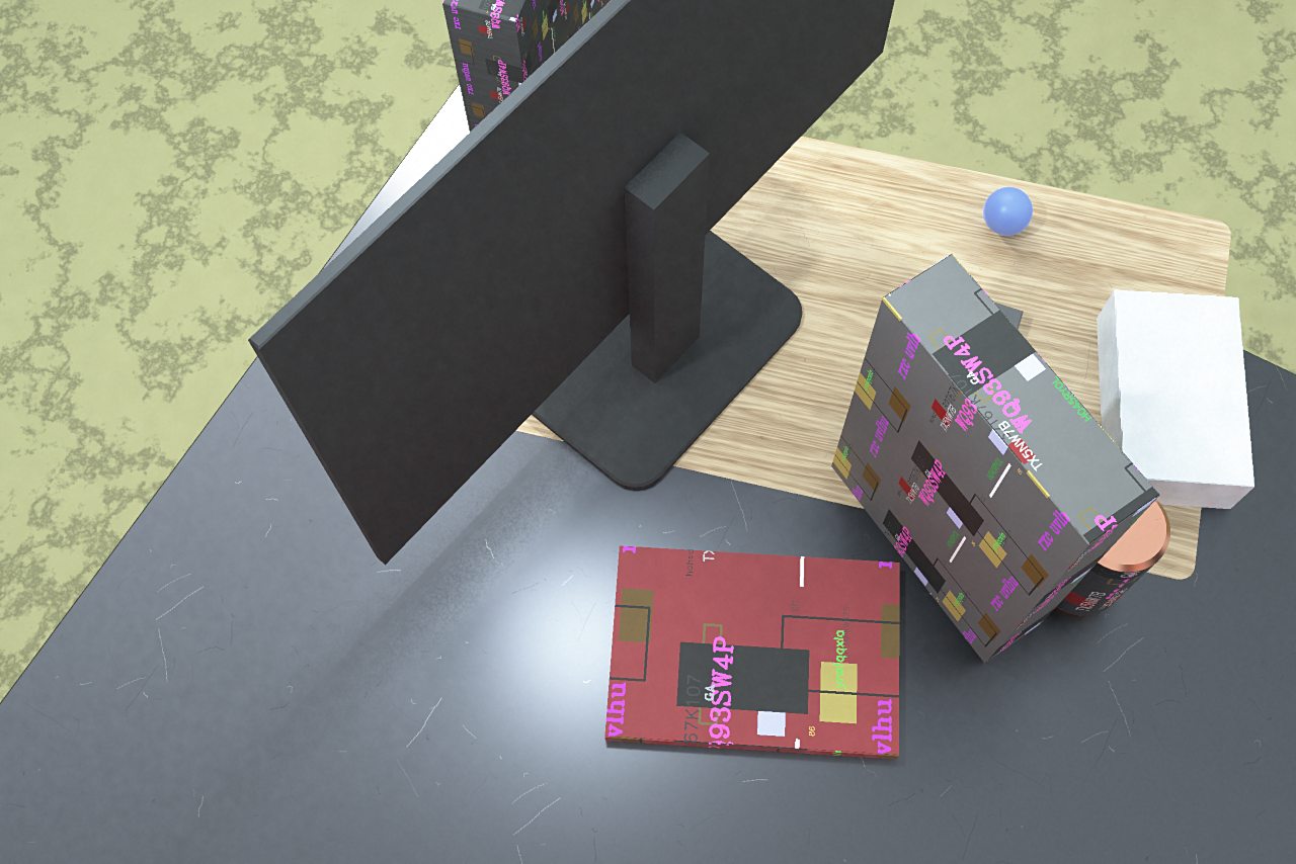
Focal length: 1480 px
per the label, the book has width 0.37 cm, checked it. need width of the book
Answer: I think there's been a mix-up: it looks like 14.6 cm, not 0.37 cm.
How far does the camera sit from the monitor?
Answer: 94.9 cm
